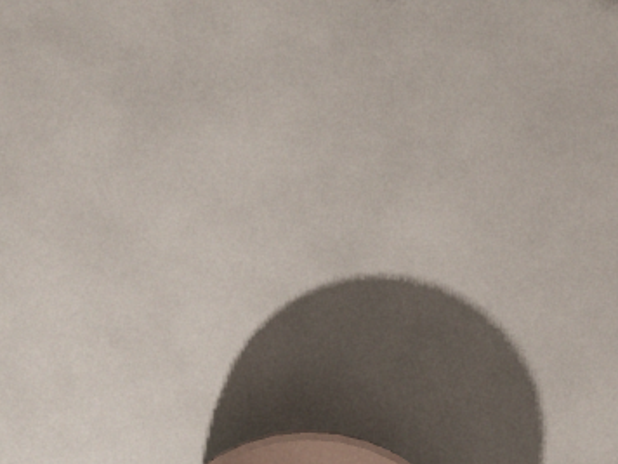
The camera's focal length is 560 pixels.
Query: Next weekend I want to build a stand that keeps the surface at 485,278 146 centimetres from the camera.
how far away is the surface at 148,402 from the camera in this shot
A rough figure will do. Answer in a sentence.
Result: The camera is 26 centimetres from the surface at 148,402.
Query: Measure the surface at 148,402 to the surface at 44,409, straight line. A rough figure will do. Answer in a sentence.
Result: They're about 5 centimetres apart.
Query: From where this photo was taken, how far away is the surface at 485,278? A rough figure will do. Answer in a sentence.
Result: It's 28 centimetres away.
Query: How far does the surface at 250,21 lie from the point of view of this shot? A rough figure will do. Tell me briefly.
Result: 27 centimetres, roughly.
